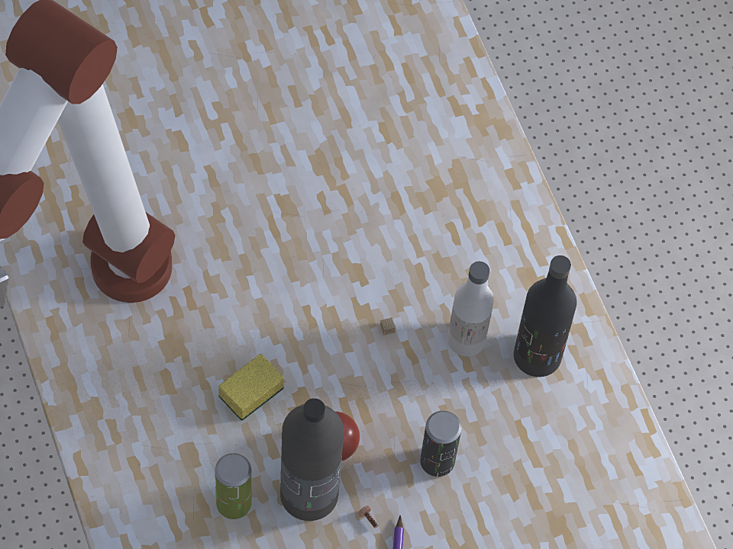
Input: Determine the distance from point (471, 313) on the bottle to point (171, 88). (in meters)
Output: roughly 0.69m
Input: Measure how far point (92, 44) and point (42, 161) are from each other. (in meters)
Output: roughly 0.84m
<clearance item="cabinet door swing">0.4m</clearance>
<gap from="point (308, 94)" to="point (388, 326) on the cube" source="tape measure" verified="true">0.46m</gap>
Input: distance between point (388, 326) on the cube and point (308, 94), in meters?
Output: 0.46m
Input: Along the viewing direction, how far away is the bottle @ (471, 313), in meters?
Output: roughly 3.46m
